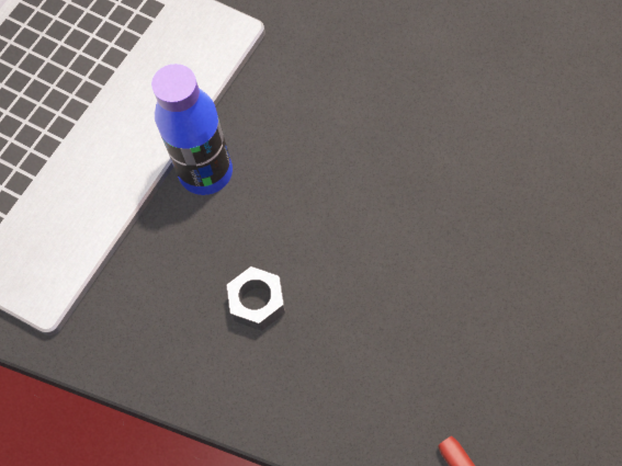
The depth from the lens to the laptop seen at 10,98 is 0.749 meters.
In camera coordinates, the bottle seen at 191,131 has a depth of 0.633 meters.
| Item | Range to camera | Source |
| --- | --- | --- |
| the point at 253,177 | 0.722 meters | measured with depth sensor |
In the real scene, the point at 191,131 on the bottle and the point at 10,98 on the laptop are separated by 0.203 meters, point to point.
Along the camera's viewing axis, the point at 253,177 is 0.722 meters out.
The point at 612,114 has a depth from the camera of 0.727 meters.
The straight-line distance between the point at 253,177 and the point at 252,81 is 0.09 meters.
